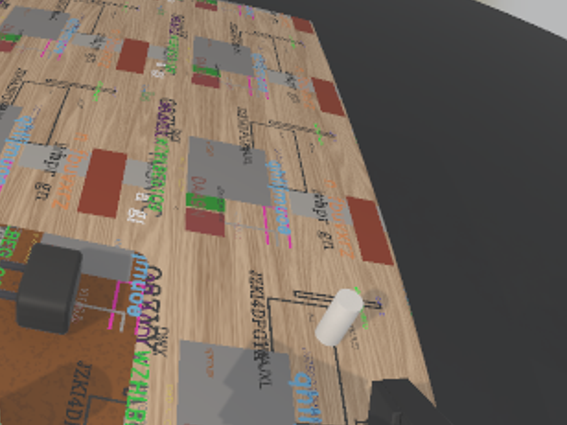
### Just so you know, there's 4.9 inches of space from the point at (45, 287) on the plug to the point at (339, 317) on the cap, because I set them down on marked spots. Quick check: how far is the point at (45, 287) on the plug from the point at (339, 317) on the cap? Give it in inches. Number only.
4.9

